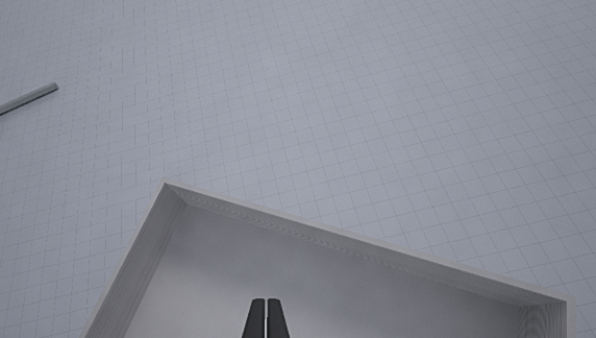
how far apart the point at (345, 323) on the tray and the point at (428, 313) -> 5.4 cm
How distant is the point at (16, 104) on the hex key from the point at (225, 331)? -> 33.8 cm
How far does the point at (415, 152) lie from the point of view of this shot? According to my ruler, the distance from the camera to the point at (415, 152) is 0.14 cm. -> 0.14 cm can't be right. It looks like about 26.7 cm.
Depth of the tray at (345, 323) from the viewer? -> 20.7 cm
